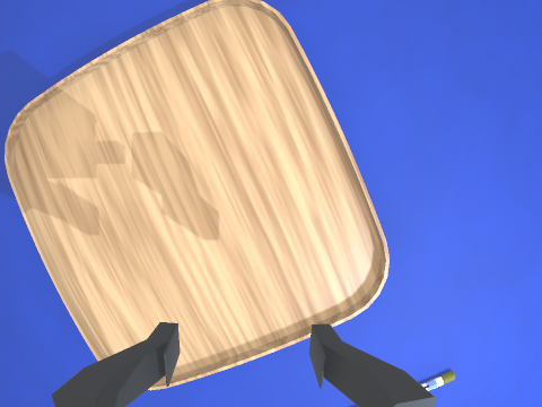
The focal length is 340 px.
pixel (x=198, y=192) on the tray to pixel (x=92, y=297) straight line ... 11.9 cm
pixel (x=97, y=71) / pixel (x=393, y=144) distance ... 22.2 cm
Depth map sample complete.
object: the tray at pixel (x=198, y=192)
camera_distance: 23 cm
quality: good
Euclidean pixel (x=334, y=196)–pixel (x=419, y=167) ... 7 cm
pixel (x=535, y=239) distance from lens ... 25.3 cm
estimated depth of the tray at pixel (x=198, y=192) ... 23 cm
